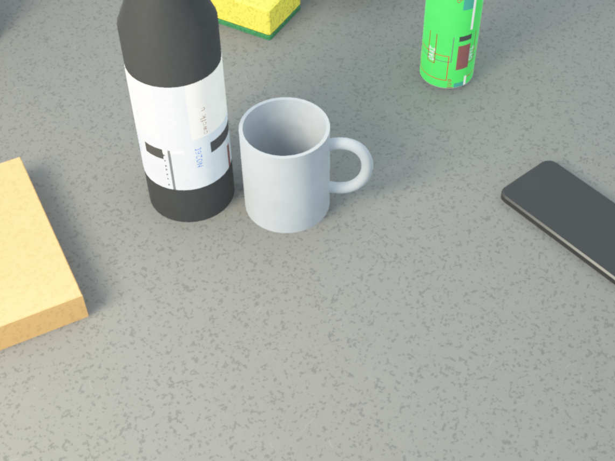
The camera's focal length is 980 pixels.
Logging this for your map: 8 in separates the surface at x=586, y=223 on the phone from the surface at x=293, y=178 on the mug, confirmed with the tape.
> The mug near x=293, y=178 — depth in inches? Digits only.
25
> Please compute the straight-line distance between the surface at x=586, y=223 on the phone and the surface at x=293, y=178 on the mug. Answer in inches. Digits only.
8
